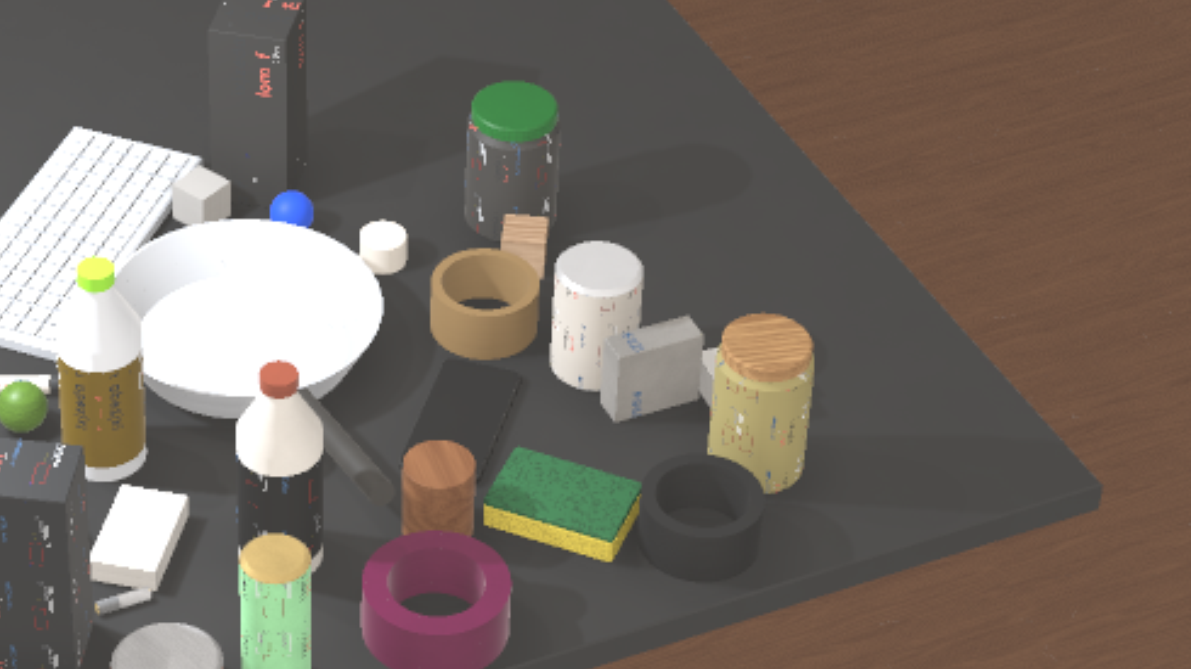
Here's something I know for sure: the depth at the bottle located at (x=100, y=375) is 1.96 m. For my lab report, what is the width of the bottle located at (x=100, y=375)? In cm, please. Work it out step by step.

Depth = 196.0 cm (from the question)
Endpoints: (60, 370), (142, 366)
Apparent size = sqrt((142 - 60)^2 + (370 - 366)^2) = 82 px
Focal length ≈ 3320 px
Physical size = depth * apparent size / focal length = 196.0 * 82 / 3320 = 4.8 cm
